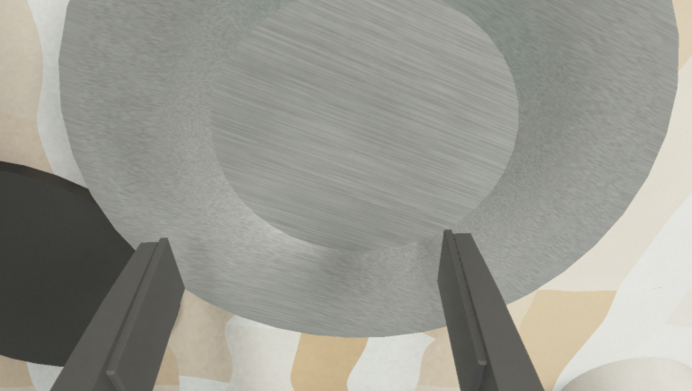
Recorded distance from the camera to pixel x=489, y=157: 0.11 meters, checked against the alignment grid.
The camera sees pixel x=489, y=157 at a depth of 0.11 meters.
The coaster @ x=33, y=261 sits 0.13 meters from the camera.
